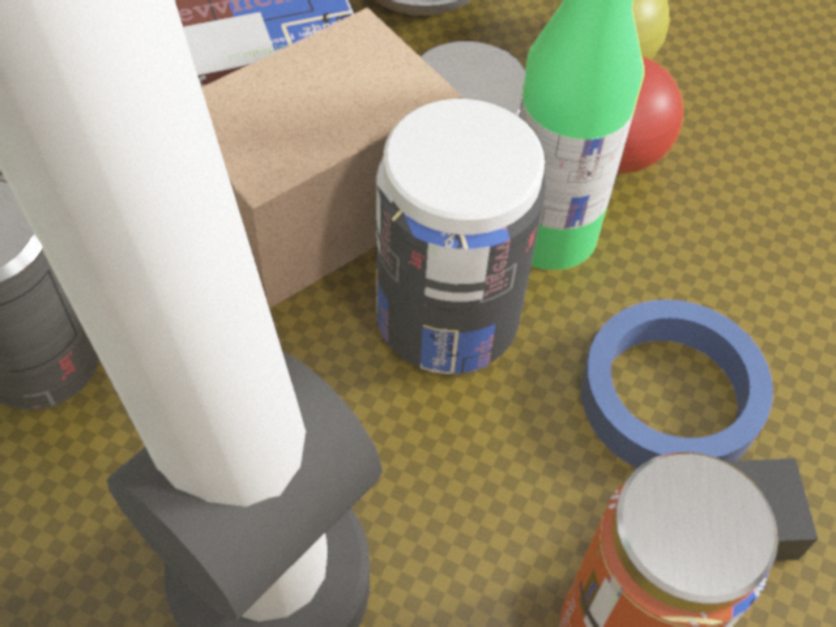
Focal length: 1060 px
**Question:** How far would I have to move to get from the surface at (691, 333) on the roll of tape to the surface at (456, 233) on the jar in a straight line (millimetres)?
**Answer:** It comes to 186 mm.

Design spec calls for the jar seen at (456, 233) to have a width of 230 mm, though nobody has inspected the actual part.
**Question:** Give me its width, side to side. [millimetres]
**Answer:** Looks like 79 mm.

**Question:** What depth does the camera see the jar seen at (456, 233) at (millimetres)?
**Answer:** It's 495 mm away.

